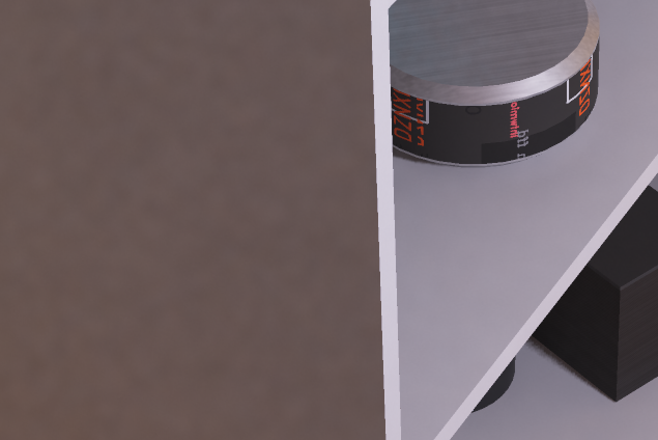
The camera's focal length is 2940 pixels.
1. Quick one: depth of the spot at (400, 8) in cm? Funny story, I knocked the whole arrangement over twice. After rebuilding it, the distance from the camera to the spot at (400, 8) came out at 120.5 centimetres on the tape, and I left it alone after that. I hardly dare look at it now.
120.5 cm
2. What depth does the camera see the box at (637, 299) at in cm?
136.8 cm
